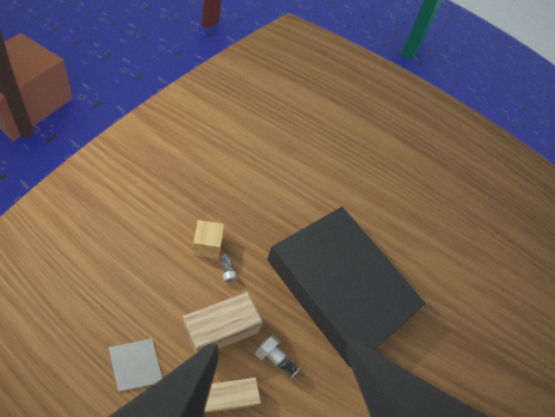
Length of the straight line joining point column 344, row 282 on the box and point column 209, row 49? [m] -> 2 m.
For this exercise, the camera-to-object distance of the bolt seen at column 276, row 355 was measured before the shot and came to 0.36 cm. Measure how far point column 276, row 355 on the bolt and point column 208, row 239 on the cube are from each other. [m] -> 0.144 m.
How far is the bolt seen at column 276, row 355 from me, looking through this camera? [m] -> I think there's been a mix-up: it looks like 0.36 m, not 0.36 cm.
